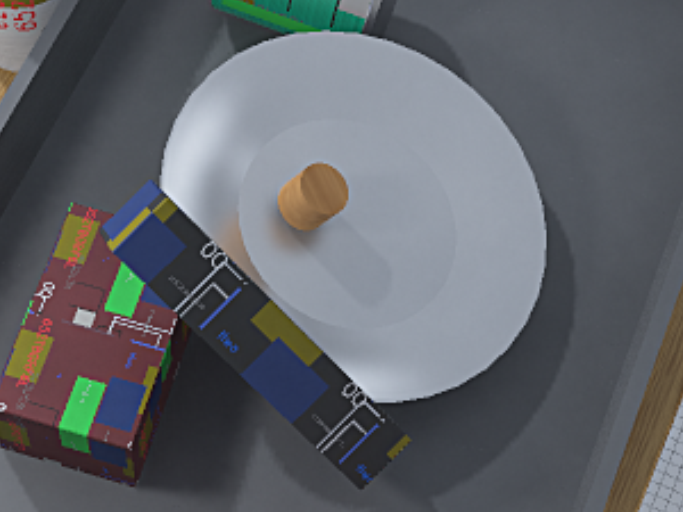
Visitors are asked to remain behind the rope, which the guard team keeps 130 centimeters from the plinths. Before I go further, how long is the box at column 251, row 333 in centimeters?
Around 19.7 centimeters.
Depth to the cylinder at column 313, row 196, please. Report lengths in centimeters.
Around 91.2 centimeters.
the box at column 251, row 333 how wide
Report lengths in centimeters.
Around 3.7 centimeters.
